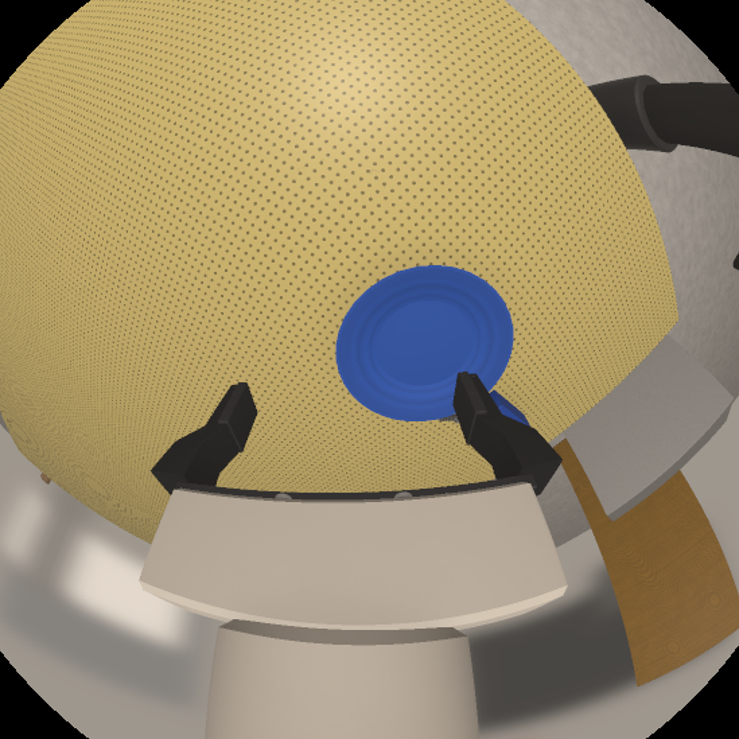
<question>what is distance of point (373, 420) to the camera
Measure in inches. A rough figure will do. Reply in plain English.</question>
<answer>Around 13 in.</answer>
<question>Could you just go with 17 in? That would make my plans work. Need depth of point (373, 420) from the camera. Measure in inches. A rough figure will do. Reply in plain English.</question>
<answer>It's roughly 13 in from the lens.</answer>
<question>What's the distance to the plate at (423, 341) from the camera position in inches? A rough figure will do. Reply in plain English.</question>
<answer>It's roughly 11 in from the lens.</answer>
